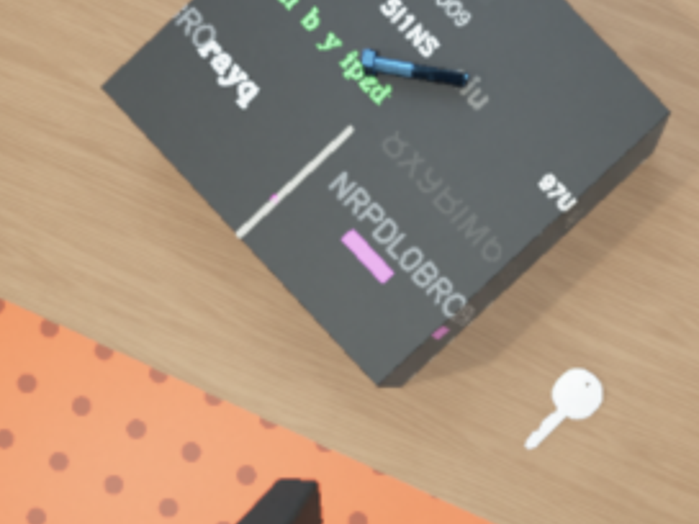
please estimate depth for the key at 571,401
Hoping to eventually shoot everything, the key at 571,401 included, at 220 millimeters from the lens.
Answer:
396 millimeters
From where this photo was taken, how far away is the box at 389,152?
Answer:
390 millimeters
